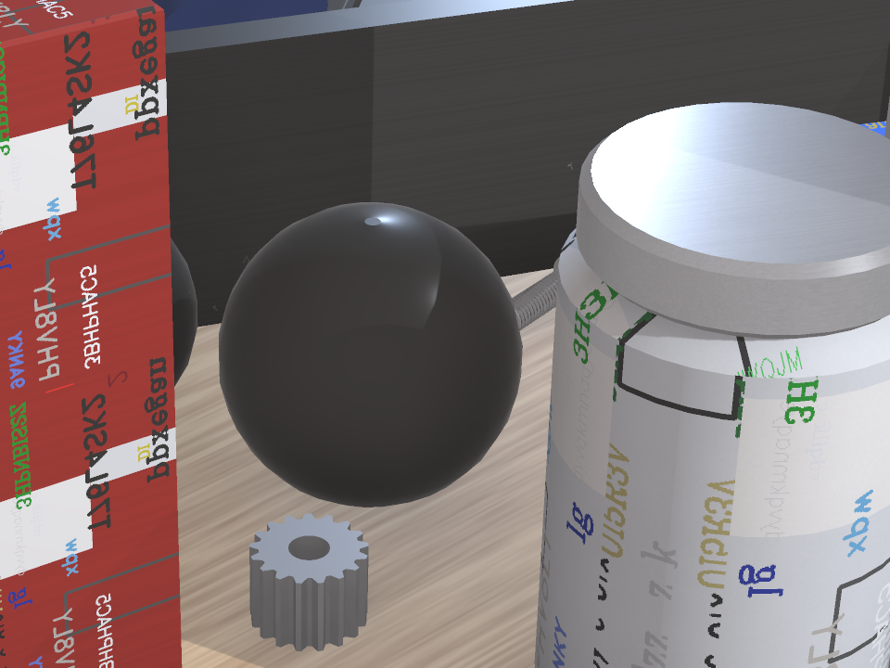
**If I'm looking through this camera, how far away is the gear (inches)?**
21.4 in, roughly.

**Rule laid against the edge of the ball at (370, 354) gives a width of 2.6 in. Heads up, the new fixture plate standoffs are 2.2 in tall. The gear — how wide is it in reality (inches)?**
1 in

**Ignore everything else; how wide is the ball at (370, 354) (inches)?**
2.6 in wide.

